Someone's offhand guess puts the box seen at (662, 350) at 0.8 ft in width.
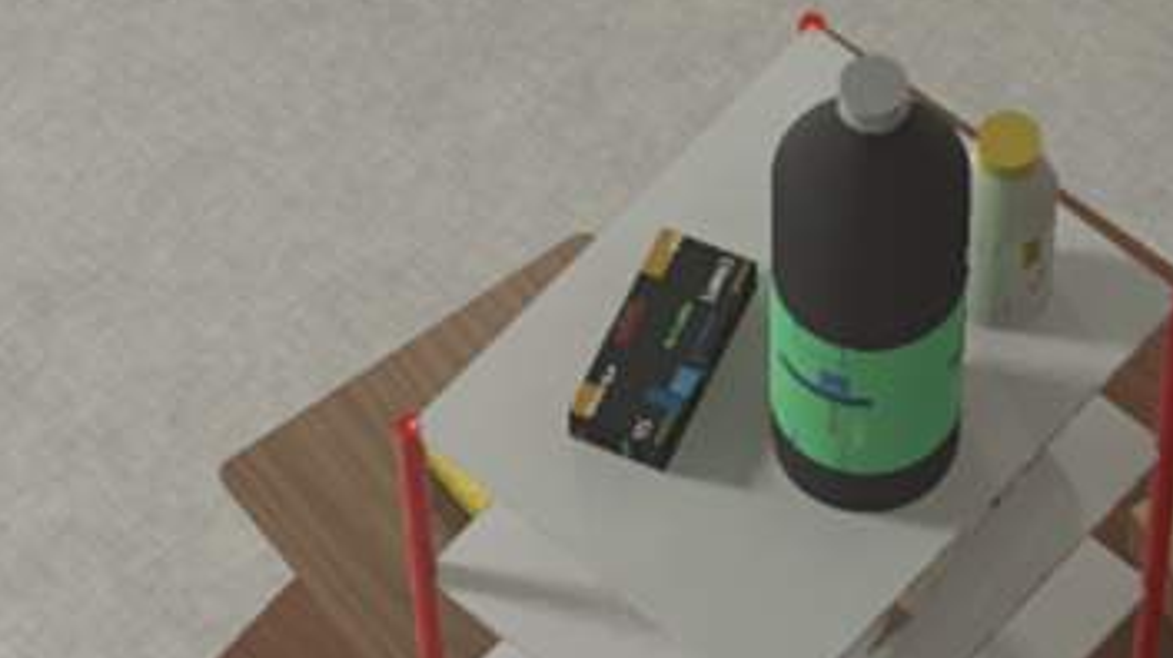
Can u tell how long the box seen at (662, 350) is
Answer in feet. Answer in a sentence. Along its longest axis, the box seen at (662, 350) measures 0.4 ft.
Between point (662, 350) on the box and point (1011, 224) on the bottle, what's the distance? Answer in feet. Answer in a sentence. Point (662, 350) on the box and point (1011, 224) on the bottle are 0.6 ft apart.
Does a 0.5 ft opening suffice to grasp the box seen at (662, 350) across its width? Yes.
